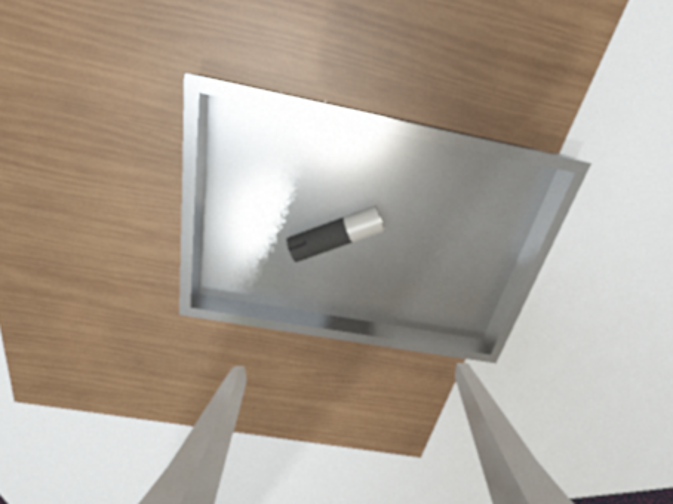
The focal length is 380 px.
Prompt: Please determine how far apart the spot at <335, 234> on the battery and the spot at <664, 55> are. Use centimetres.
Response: 17.4

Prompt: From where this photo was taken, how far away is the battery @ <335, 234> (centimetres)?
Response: 19.3

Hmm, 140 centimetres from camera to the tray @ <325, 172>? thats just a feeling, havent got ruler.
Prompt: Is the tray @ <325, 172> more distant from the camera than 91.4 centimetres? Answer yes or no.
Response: No.

